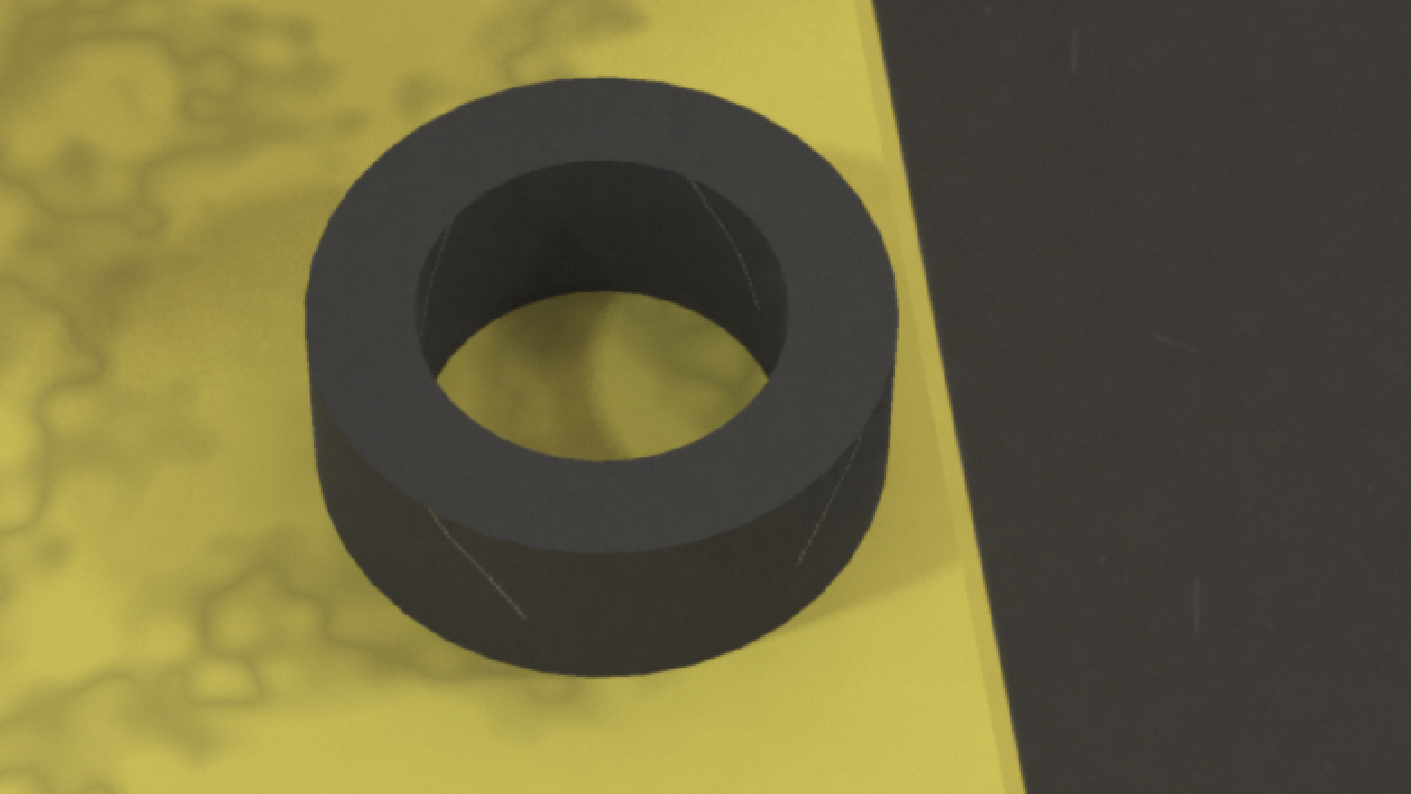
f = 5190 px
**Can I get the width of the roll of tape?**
It's about 0.049 meters across.

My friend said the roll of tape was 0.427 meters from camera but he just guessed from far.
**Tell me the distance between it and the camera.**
Somewhere near 0.459 meters.

